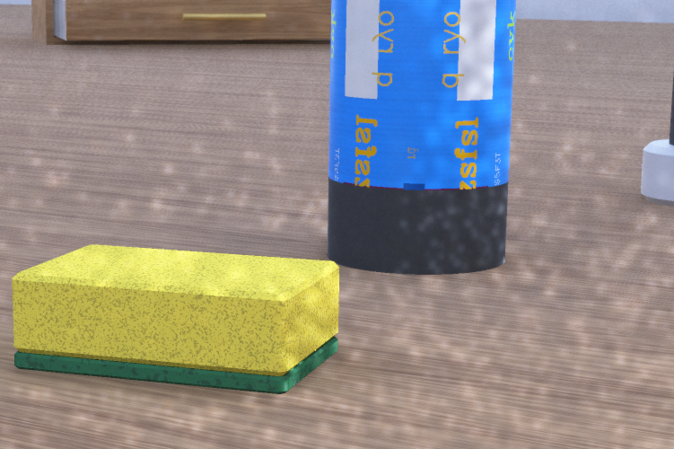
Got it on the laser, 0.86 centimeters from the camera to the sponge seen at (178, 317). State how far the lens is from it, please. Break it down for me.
0.86 centimeters can't be right, so I'll go by the picture.
Actual size ≈ 11.9 cm
Edges: (12, 307), (337, 329)
Size in the image = √((337 - 12)² + (329 - 307)²) = 326 px
Focal length ≈ 1600 px
Depth = focal length × actual size / size in the image = 1600 × 11.9 / 326 = 58.4 cm
